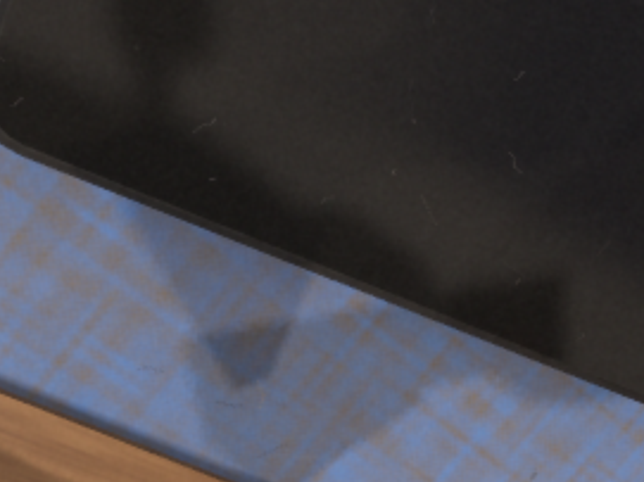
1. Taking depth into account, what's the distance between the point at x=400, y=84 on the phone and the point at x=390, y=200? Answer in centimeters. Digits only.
1.9
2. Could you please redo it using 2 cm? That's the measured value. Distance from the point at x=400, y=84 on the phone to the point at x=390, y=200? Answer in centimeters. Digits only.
2
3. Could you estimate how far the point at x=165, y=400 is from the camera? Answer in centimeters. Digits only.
18.9
